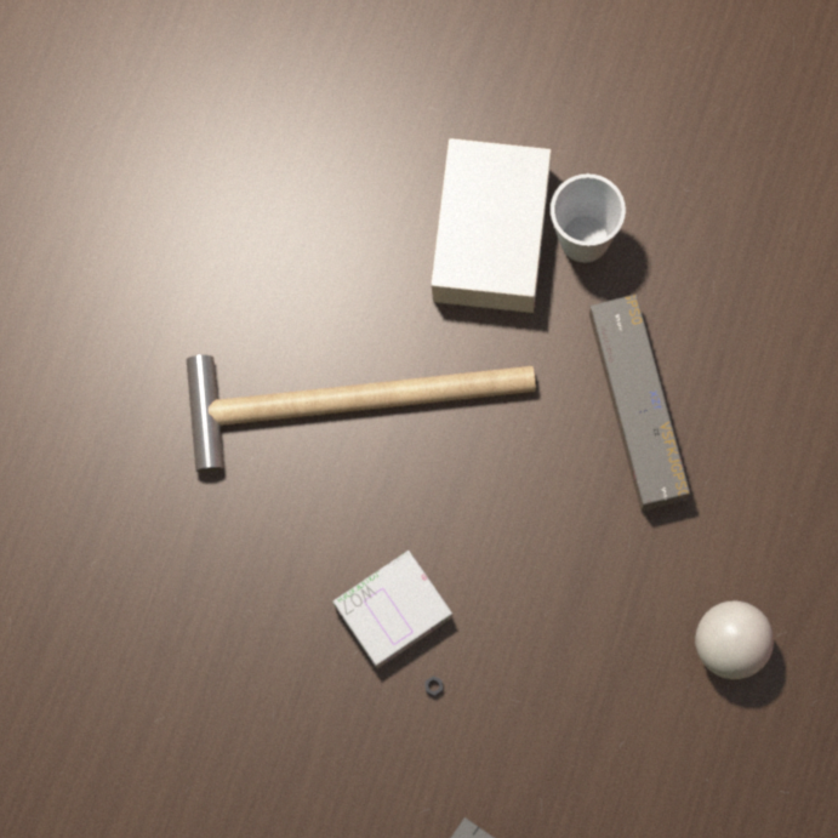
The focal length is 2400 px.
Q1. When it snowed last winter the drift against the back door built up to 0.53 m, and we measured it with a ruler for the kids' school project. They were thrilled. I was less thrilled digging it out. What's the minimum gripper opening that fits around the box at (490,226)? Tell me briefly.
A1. The span of the box at (490,226) from edge to edge is 0.1 m.

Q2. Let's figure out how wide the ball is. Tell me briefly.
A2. The span of the ball from edge to edge is 0.07 m.

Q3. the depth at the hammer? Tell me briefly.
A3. In camera coordinates, the hammer has a depth of 2.29 m.

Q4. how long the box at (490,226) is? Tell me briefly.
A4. Along its longest axis, the box at (490,226) measures 0.16 m.

